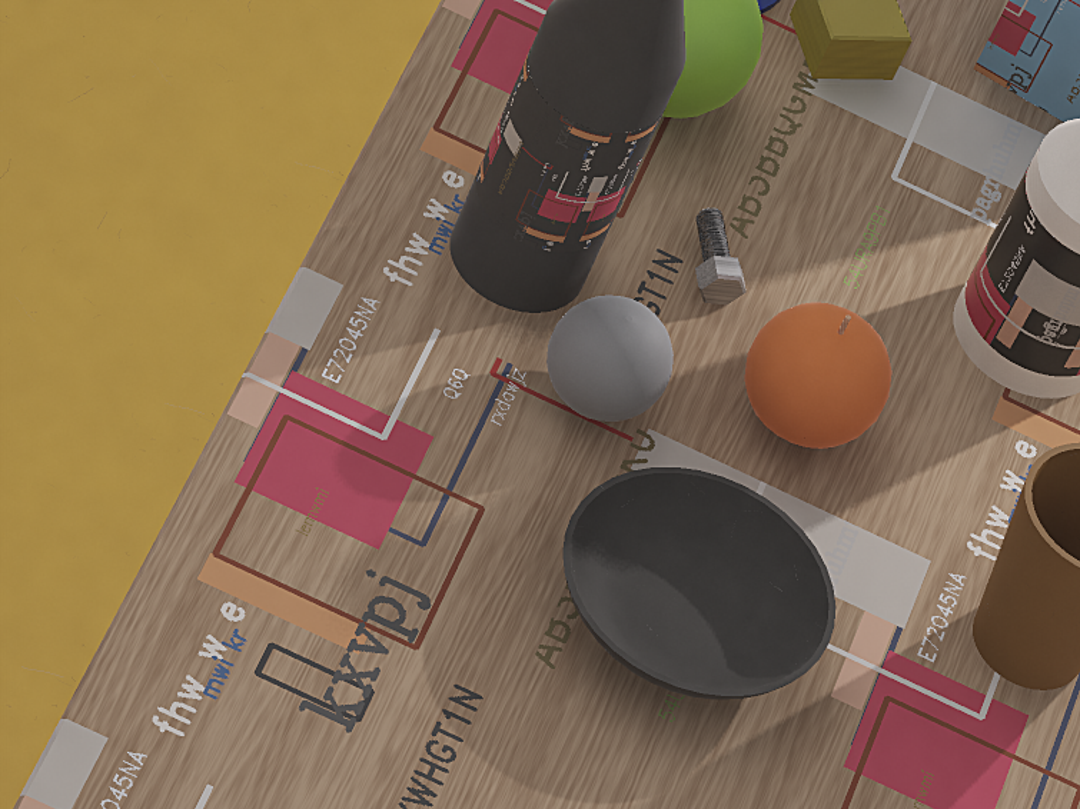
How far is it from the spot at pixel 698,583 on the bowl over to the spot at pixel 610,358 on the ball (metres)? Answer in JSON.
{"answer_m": 0.1}
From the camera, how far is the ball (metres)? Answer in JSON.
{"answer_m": 2.33}
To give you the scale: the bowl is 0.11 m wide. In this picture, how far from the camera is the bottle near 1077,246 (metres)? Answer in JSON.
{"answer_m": 2.29}
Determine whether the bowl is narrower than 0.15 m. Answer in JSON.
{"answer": true}
